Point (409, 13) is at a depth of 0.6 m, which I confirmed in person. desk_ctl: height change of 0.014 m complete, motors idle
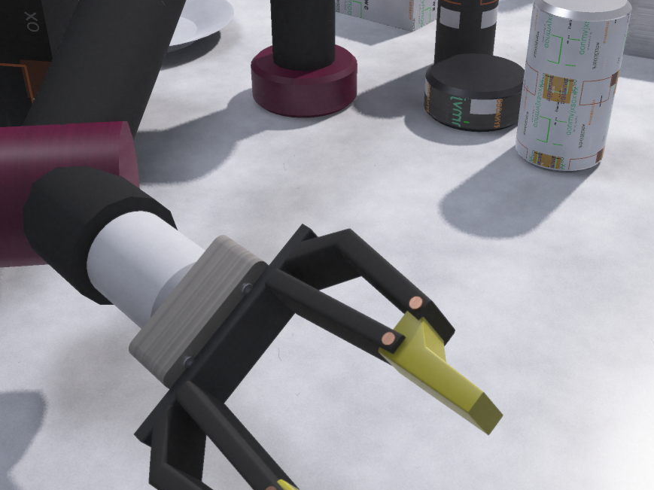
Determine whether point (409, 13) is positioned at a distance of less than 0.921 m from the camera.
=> Yes
